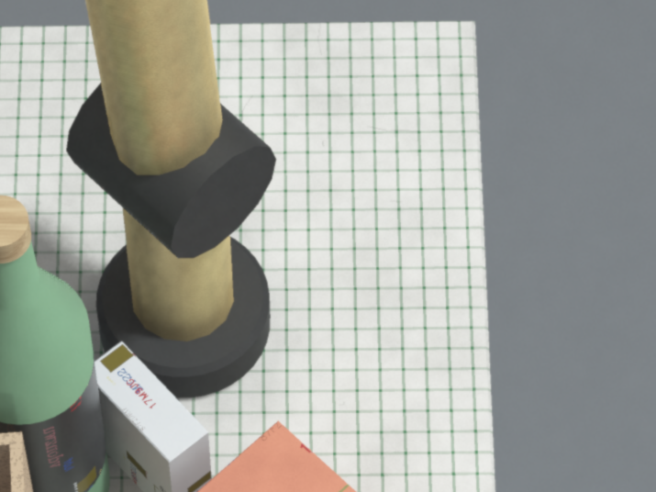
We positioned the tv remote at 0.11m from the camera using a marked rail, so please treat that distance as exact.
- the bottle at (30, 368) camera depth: 1.69m.
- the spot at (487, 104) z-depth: 3.08m.
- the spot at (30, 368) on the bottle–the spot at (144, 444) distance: 0.14m.
